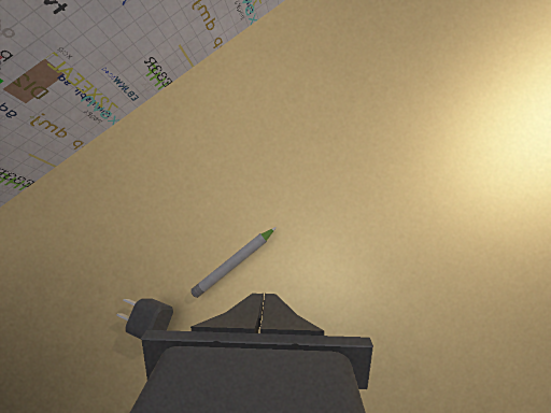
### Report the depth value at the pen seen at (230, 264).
~22.8 cm

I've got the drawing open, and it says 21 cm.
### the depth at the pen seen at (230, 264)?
21 cm

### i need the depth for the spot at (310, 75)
~26.3 cm

